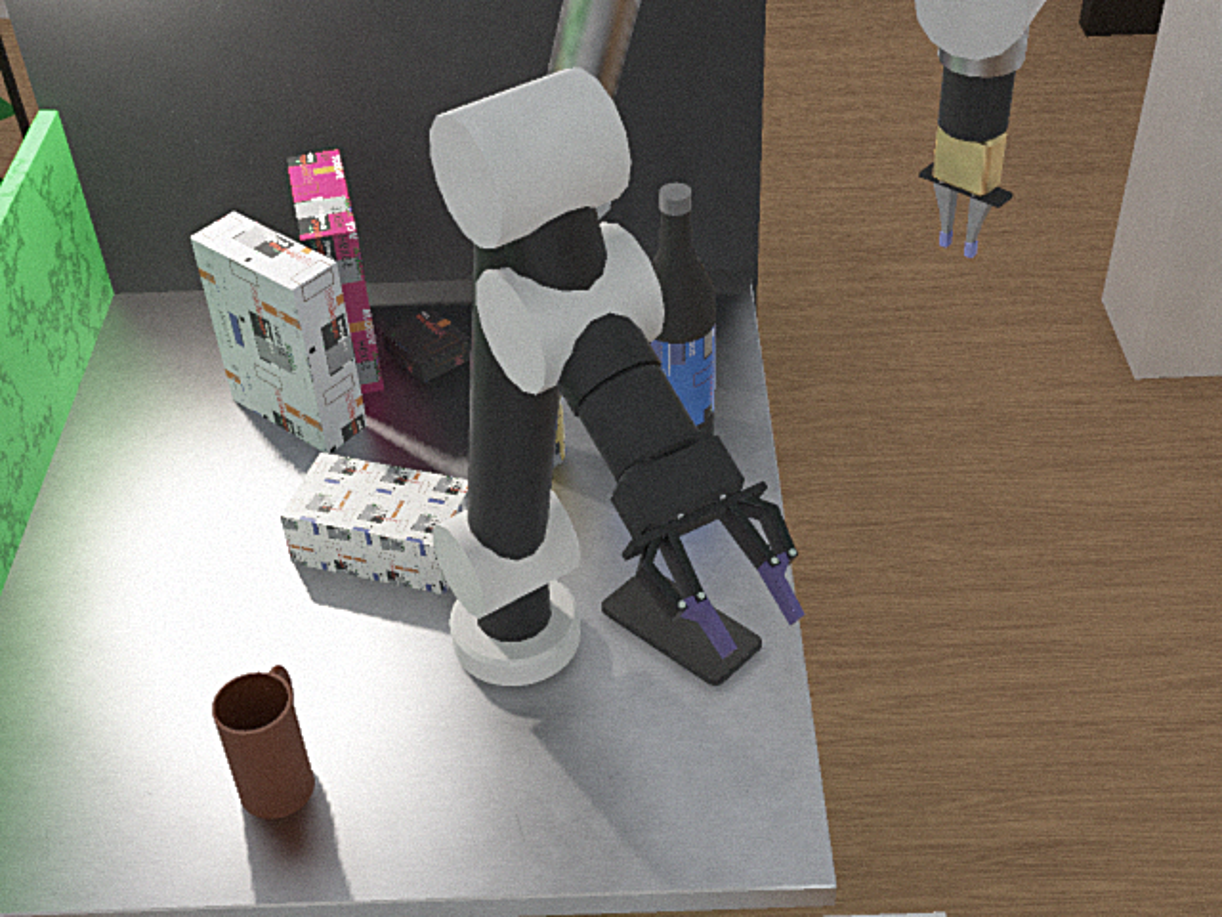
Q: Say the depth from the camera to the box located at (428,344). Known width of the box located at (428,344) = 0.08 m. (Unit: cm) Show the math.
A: Real size = 8.0 cm, as given
Opposite edges: (398, 359), (458, 329)
Apparent size = sqrt((458 - 398)**2 + (359 - 329)**2) = 67 px
Focal length ~ 1560 px
Distance from the camera = focal length * real size / apparent size = 1560 * 8.0 / 67 = 186.3 cm
